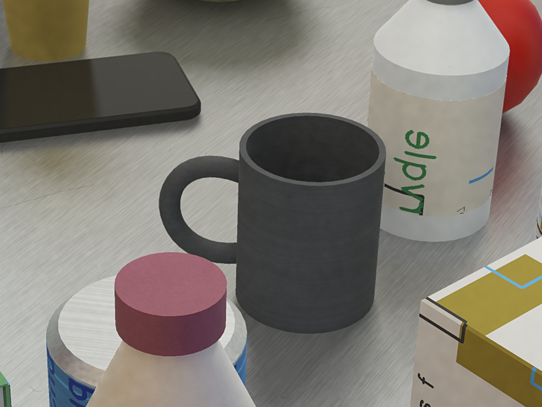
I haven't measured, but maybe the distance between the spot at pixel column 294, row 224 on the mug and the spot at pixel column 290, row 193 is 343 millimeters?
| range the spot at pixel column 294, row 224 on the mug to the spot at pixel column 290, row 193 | 16 millimeters |
